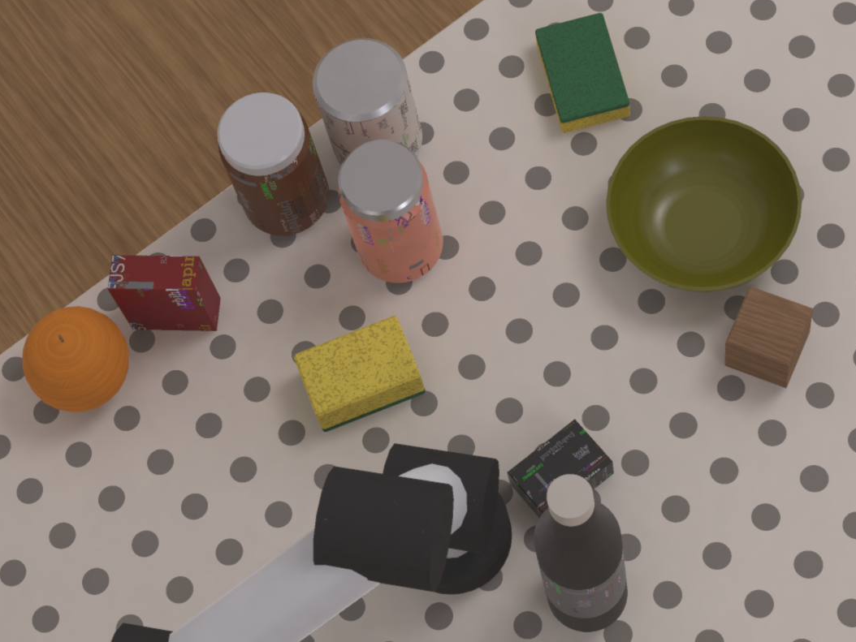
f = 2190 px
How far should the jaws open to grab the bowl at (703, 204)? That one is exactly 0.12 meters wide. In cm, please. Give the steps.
True size = 12.0 cm (as stated)
So the width is 12.0 cm.
